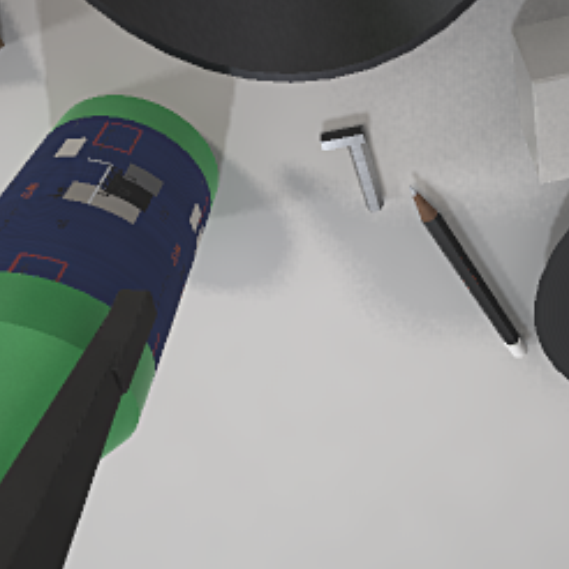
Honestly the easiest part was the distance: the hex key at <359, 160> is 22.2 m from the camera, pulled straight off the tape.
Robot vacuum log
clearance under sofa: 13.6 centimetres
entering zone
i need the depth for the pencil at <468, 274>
25.6 centimetres.
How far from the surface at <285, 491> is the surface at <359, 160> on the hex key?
29.7 centimetres.
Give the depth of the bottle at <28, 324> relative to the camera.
15.3 centimetres.
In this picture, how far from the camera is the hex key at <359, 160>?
It looks closer to 22.2 centimetres, so I'd double-check that 22.2 m.
